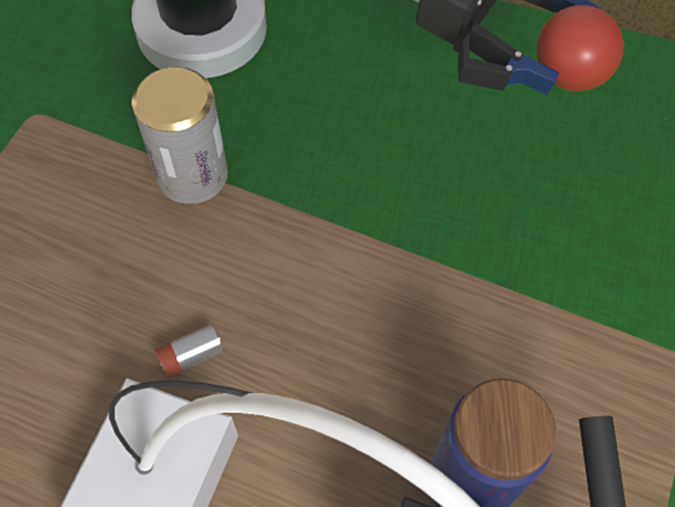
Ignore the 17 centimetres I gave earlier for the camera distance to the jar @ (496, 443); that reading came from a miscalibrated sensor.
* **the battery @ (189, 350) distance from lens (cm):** 68.6
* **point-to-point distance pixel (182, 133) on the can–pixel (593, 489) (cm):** 40.6
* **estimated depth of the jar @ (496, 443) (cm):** 52.4
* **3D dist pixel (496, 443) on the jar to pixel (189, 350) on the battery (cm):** 27.6
